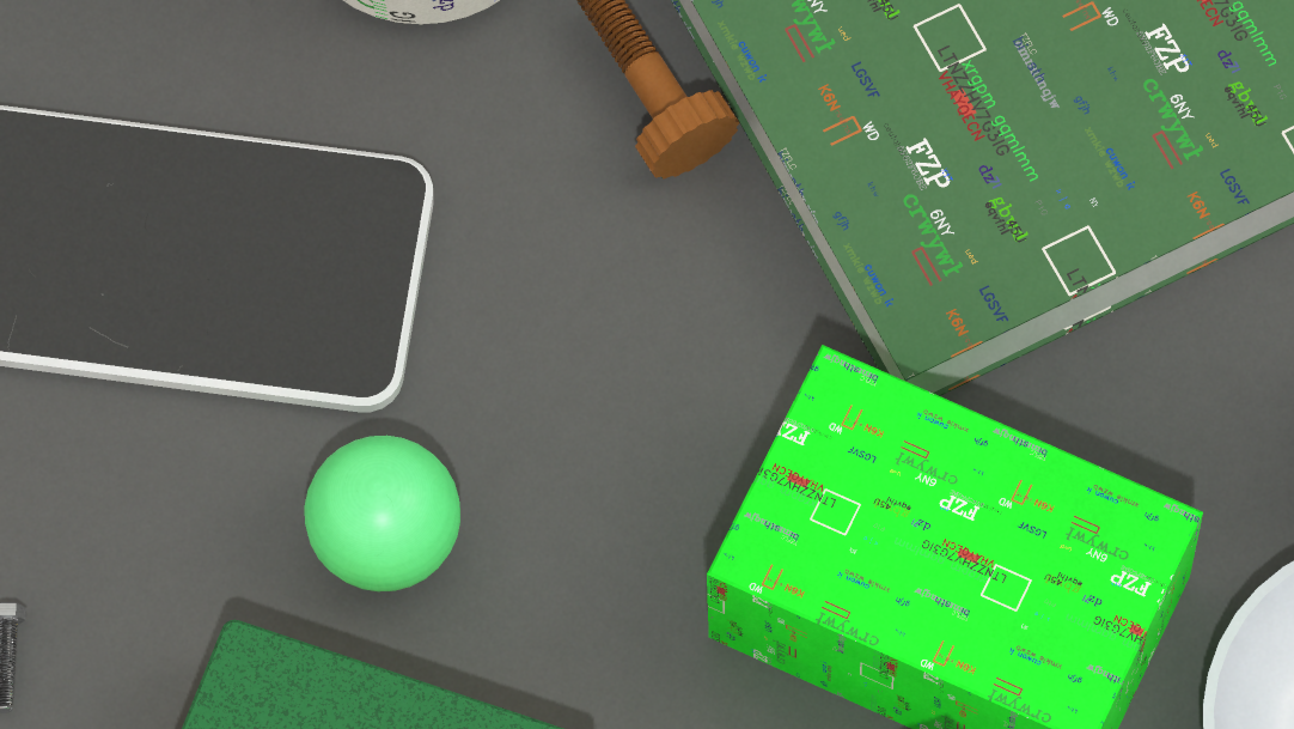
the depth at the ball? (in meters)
1.55 meters

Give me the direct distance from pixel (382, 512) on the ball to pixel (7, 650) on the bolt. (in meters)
0.11 meters

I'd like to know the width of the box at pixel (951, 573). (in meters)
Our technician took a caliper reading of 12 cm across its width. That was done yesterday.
0.12 meters

